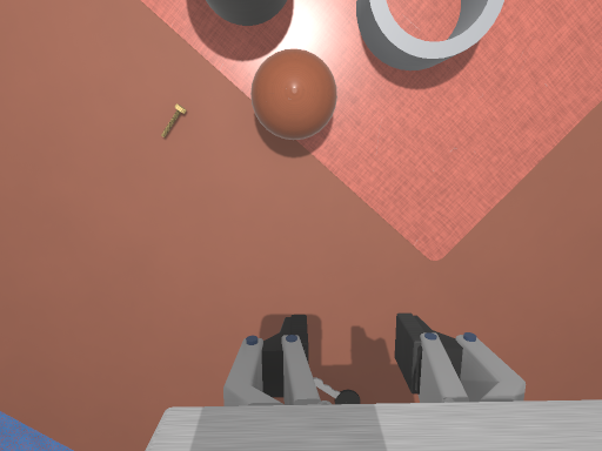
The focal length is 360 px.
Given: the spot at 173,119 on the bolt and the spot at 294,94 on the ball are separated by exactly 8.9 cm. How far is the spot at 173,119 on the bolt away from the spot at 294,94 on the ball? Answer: 8.9 cm
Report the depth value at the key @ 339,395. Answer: 28.1 cm
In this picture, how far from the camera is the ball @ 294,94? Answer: 18.2 cm
